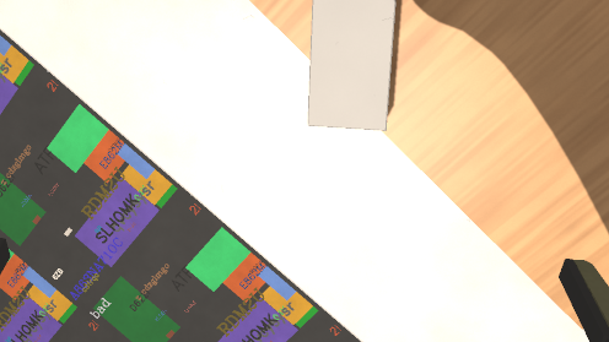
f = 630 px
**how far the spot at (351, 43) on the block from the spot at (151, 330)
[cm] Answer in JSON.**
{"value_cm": 105.4}

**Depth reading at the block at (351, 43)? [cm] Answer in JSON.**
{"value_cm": 32.2}

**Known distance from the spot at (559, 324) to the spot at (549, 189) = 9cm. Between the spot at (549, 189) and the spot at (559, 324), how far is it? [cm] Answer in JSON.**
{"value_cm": 9}

